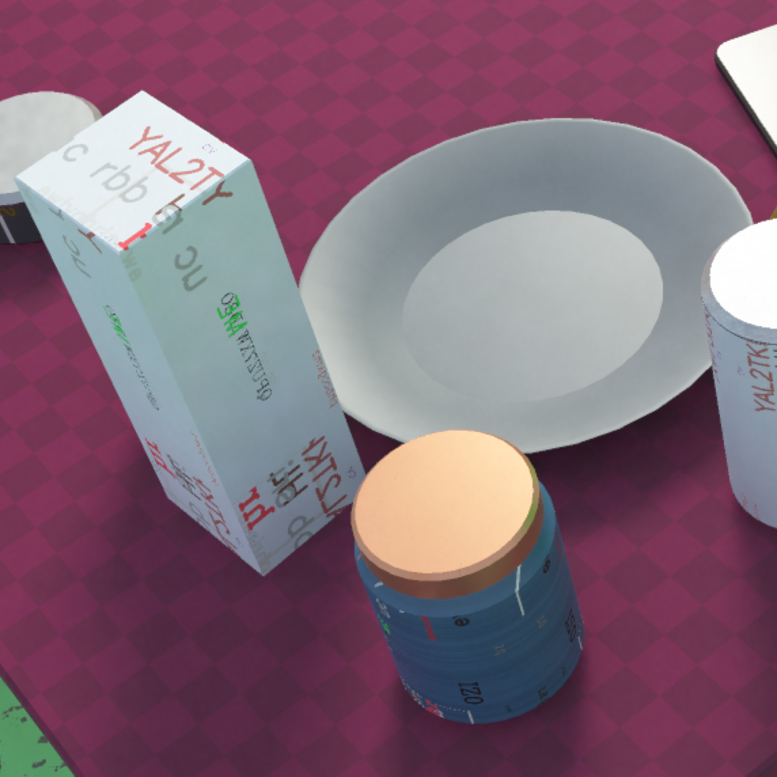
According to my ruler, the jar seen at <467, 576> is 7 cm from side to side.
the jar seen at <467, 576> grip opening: 7 cm
